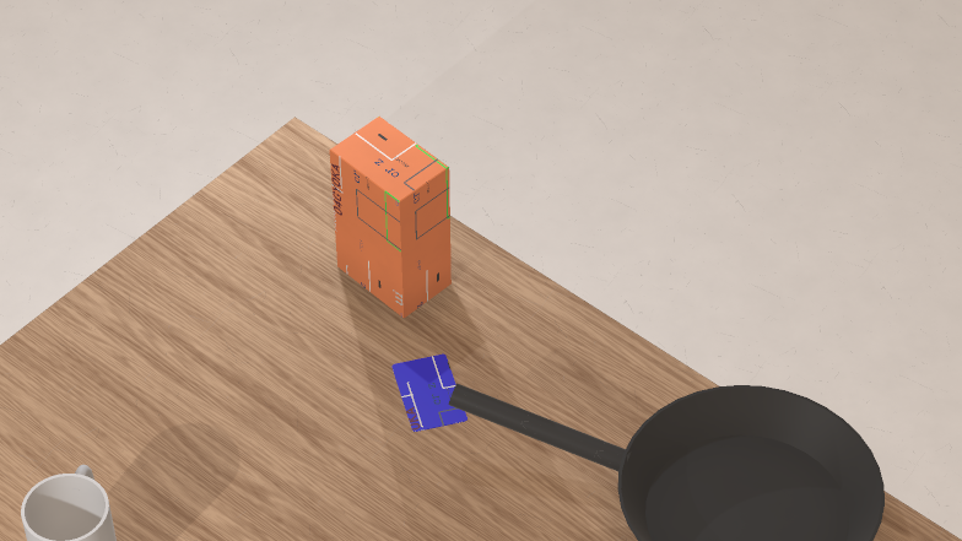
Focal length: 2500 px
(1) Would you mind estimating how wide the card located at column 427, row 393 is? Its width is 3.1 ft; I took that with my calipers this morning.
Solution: About 0.2 ft, going by the photo. Is 3.1 ft a typo?
